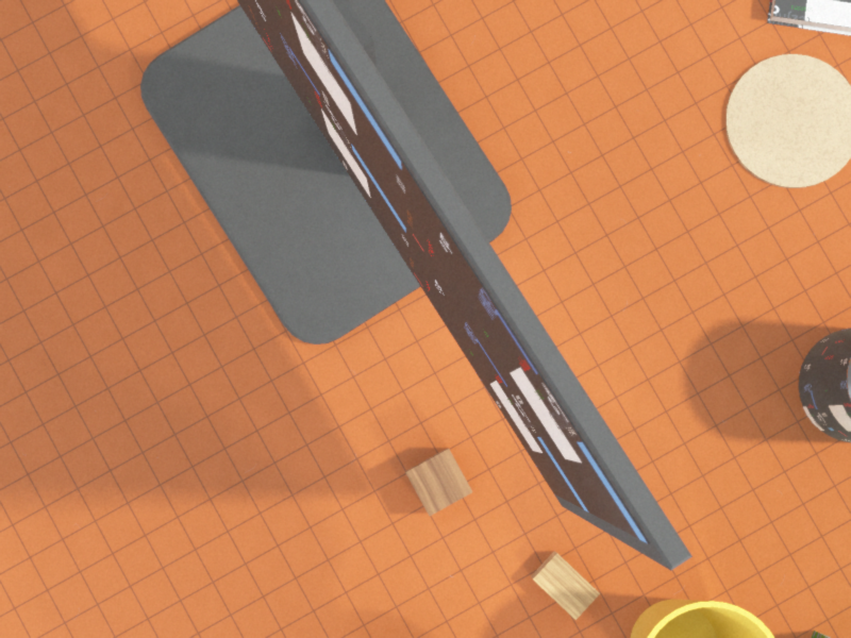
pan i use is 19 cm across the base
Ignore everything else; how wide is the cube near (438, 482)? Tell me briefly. 3 cm wide.
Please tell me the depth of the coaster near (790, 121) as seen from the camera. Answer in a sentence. I'd estimate 89.6 cm.
